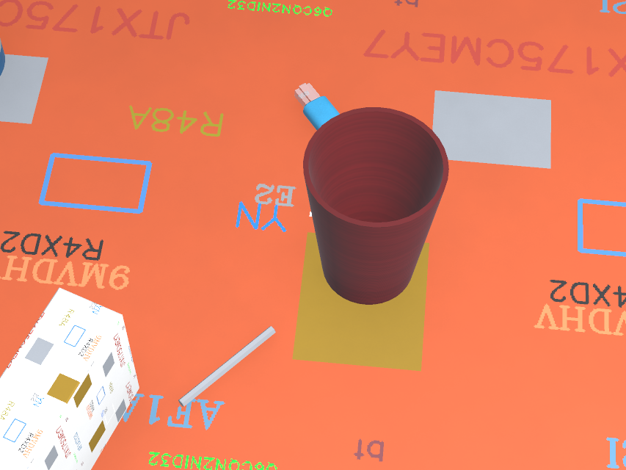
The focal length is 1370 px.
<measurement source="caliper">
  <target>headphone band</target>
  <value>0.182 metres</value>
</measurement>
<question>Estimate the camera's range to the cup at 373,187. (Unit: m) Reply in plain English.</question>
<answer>The range from the camera to the cup at 373,187 is 0.817 metres.</answer>
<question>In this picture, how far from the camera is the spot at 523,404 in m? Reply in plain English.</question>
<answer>The camera depth at the spot at 523,404 is 0.789 metres.</answer>
